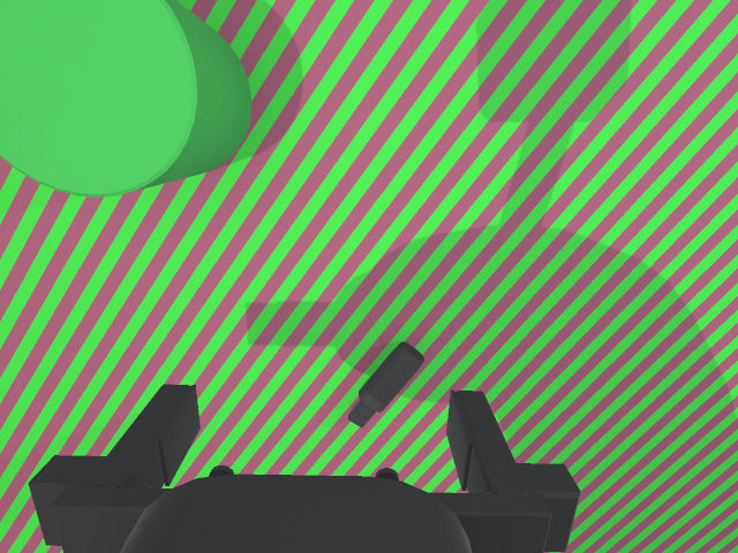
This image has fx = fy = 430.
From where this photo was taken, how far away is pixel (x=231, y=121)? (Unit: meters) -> 0.14 meters
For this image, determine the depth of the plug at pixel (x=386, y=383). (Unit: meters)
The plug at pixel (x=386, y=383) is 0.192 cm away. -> That 0.192 cm doesn't fit this picture. I'd estimate 0.192 meters.
